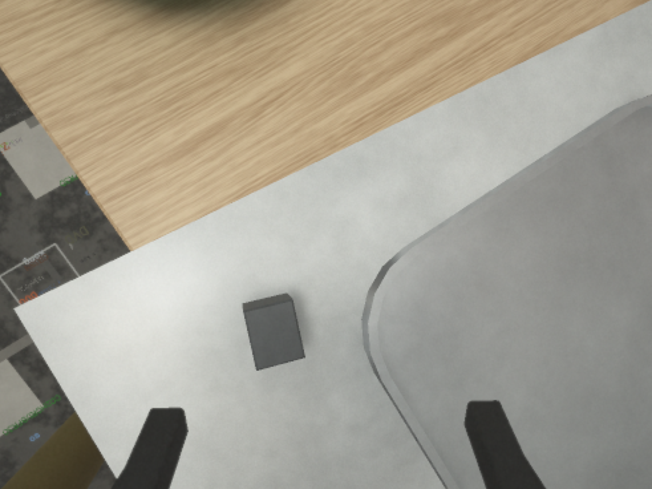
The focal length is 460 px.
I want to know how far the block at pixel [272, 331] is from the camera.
about 9.1 inches
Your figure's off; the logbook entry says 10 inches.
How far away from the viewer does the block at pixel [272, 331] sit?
10 inches
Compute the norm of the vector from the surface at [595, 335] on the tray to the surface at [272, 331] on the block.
about 9.3 inches
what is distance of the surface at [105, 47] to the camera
about 10.5 inches
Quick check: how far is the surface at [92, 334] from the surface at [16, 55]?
about 6.3 inches
